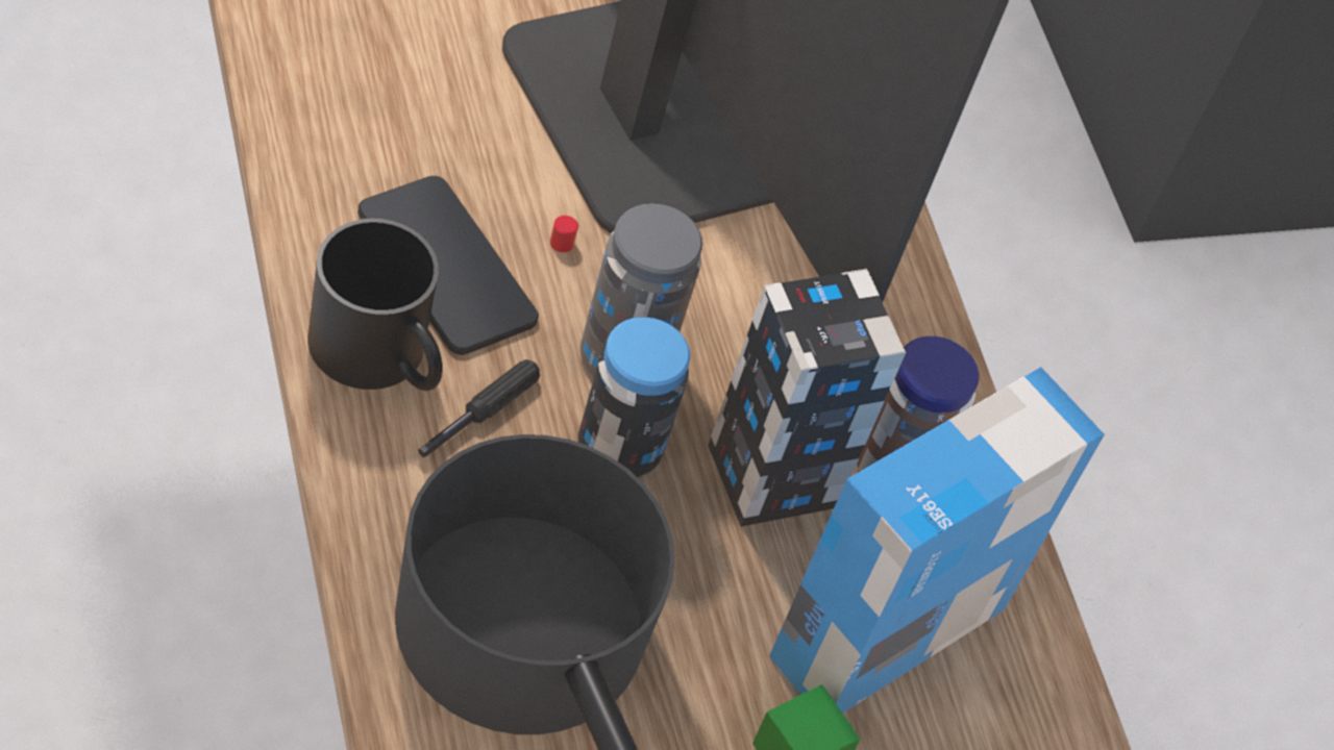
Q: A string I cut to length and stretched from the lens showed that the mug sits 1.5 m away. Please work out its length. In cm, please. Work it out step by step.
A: Depth ≈ 150.0 cm (given)
Endpoints: (375, 219), (375, 389)
Size in the image = 389 − 219 = 170 px
Focal length ≈ 2500 px
True size = depth × size in the image / focal length = 150.0 × 170 / 2500 = 10.2 cm
